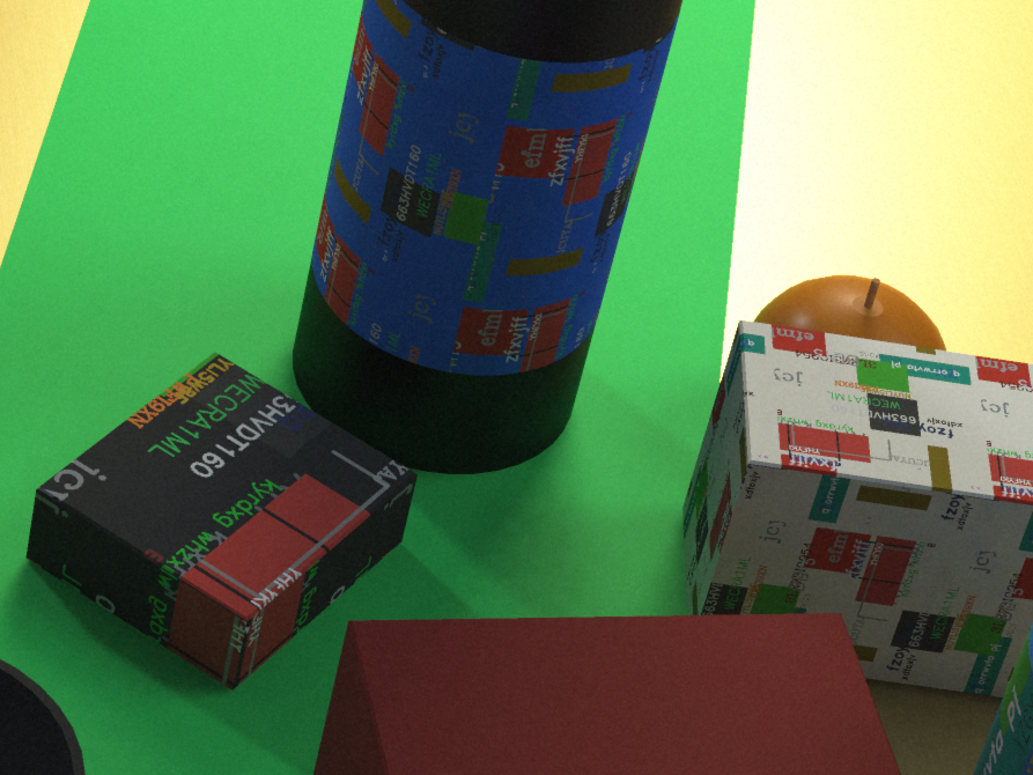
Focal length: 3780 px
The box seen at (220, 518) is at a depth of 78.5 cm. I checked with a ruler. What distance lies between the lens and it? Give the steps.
Distance = 78.5 cm (from the question)
So the depth is 78.5 cm.
